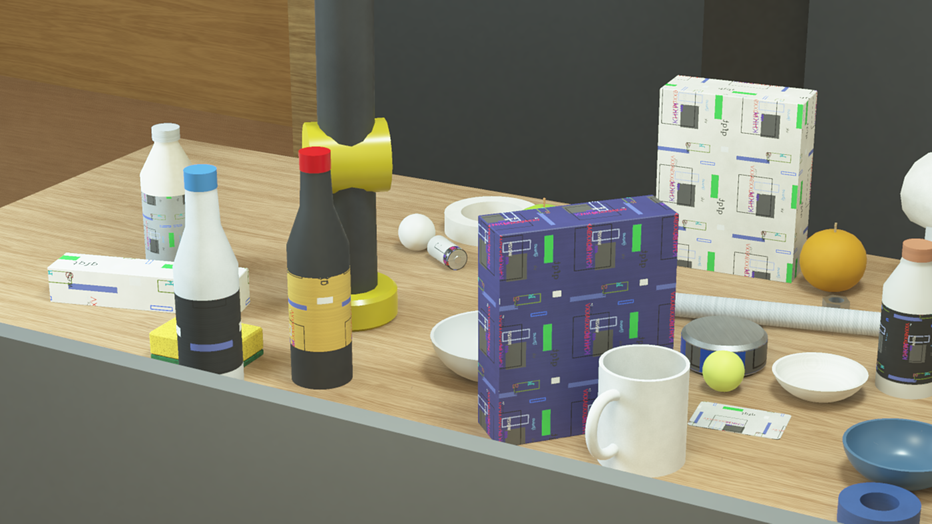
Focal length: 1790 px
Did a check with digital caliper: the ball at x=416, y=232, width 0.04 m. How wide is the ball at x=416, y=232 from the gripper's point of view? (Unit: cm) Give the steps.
Real size ~ 4.0 cm (from the question)
There's nothing to calculate: the width is 4.0 cm.
